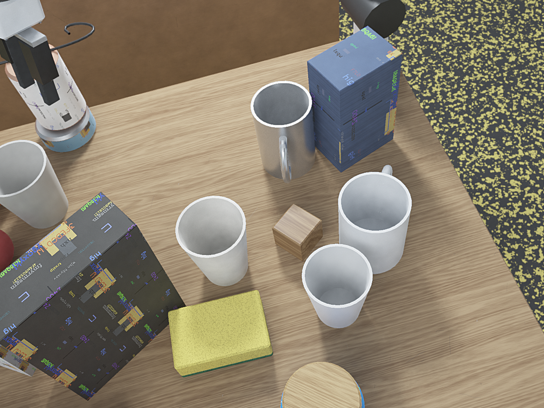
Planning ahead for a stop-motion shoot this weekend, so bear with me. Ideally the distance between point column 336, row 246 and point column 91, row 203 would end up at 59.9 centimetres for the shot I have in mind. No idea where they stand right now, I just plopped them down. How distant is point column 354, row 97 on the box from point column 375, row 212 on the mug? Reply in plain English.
The straight-line distance between point column 375, row 212 on the mug and point column 354, row 97 on the box is 15.3 centimetres.
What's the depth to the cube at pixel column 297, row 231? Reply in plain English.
In camera coordinates, the cube at pixel column 297, row 231 has a depth of 71.6 centimetres.
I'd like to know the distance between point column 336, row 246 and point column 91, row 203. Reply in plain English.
The Euclidean distance from point column 336, row 246 to point column 91, row 203 measures 26.6 centimetres.
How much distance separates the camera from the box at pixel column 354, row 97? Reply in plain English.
The range from the camera to the box at pixel column 354, row 97 is 69.7 centimetres.
